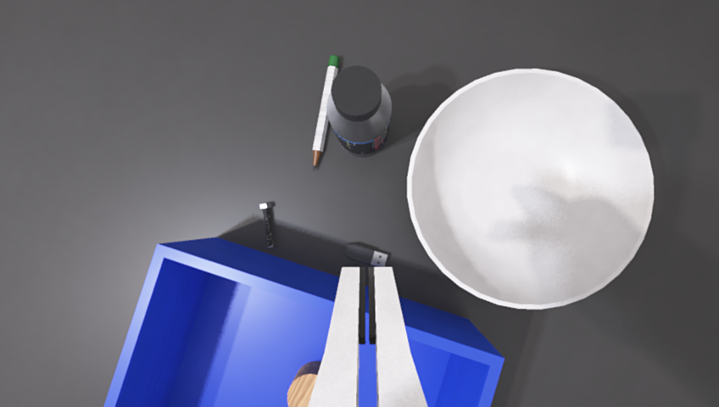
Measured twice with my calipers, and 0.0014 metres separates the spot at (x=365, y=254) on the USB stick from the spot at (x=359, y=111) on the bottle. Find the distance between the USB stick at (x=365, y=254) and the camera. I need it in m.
0.291 metres
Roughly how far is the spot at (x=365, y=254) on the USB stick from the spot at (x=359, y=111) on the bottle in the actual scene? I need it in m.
About 0.131 metres, going by the photo. Is 0.0014 metres a typo?
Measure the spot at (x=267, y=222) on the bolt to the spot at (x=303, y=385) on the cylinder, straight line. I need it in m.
0.133 metres
